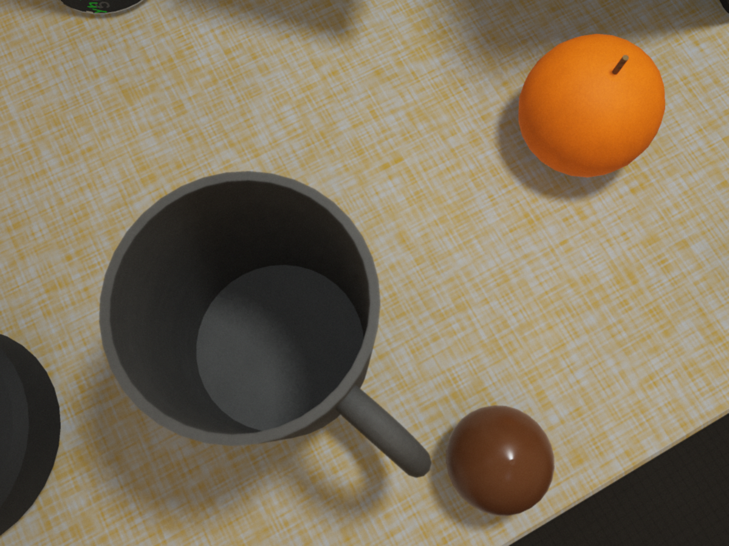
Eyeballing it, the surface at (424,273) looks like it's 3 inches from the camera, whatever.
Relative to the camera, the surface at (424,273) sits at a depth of 11 inches.
